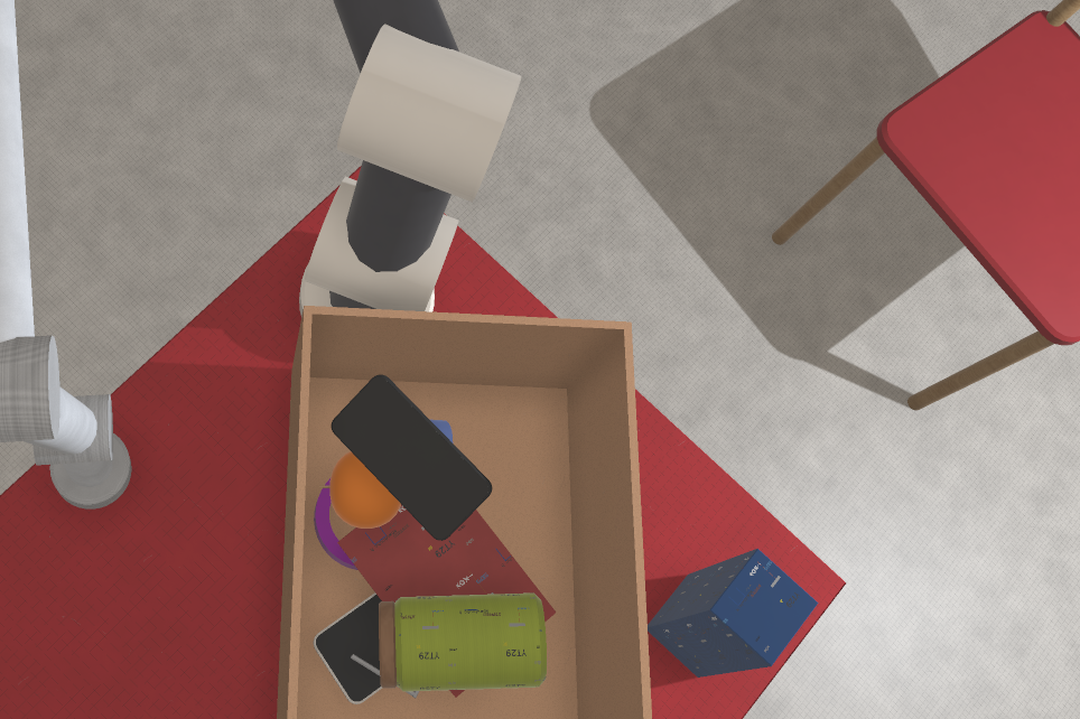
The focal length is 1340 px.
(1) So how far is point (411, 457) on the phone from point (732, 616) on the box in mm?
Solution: approximately 312 mm
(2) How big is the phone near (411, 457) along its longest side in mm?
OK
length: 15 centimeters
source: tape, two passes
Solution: 150 mm
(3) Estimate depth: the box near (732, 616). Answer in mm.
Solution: approximately 1171 mm
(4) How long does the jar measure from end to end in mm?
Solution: approximately 150 mm
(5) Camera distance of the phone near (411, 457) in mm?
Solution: approximately 1213 mm
